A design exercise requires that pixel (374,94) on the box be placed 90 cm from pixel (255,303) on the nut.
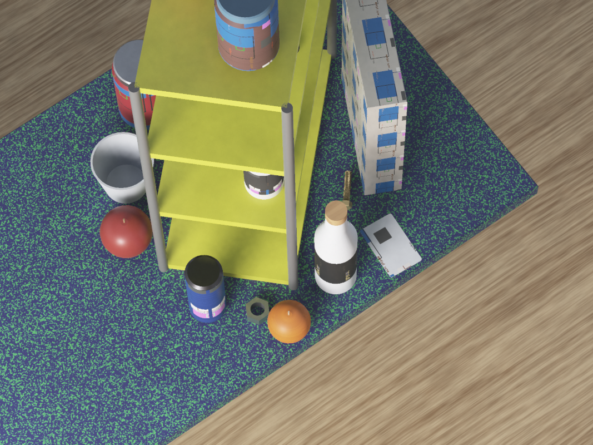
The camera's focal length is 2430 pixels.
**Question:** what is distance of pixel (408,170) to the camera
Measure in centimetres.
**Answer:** Along the camera's viewing axis, pixel (408,170) is 355cm out.

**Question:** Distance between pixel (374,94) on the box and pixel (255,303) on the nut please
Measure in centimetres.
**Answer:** The vector from pixel (374,94) on the box to pixel (255,303) on the nut has a length of 38cm.

